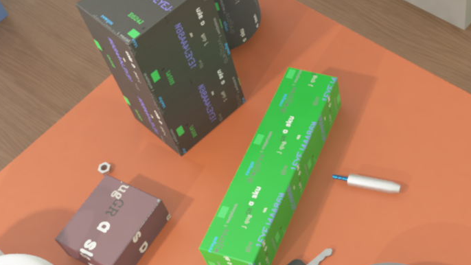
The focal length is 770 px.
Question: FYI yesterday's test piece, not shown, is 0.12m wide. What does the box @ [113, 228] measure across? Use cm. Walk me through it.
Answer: Distance from the camera ≈ 60.8 cm
Edge pixels: (82, 204), (146, 250)
Span in pixels = √((146 − 82)² + (250 − 204)²) = 79 px
Real span = distance from the camera × span in pixels / focal length = 60.8 × 79 / 770 = 6.2 cm
